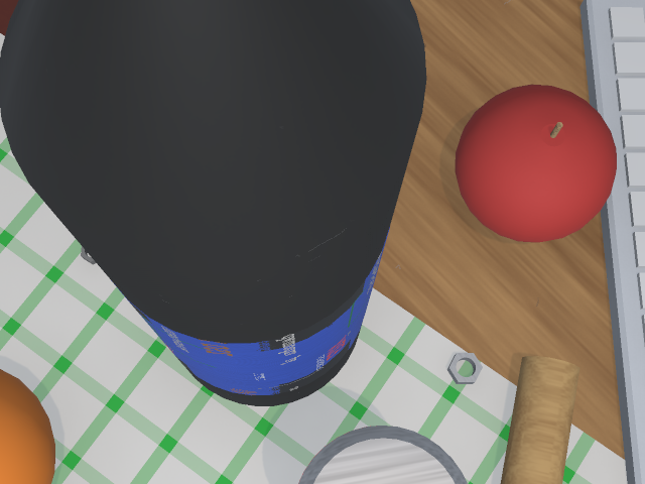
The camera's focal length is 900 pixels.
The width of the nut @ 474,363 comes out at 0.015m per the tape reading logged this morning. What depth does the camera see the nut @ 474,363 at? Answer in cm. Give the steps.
True size = 1.5 cm (from the question)
Edge pixels: (447, 368), (481, 368)
Apparent size = 481 - 447 = 34 px
Depth = focal length · true size / apparent size = 900 · 1.5 / 34 = 39.7 cm
